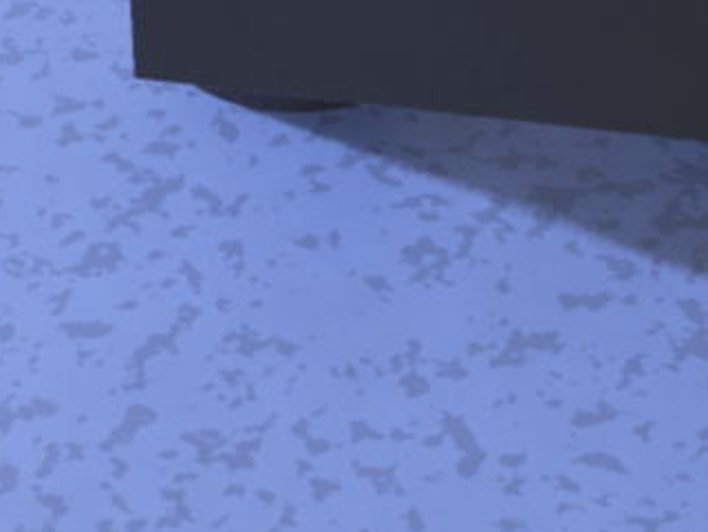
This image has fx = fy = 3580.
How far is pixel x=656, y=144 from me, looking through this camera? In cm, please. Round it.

93 centimeters.

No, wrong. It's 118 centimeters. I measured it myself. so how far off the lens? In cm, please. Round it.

118 centimeters from the camera.

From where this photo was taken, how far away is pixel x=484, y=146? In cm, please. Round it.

The camera is 118 centimeters from pixel x=484, y=146.

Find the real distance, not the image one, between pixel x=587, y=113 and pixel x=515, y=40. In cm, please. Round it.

It comes to 3 centimeters.

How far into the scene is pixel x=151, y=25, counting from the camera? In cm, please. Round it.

The camera is 95 centimeters from pixel x=151, y=25.

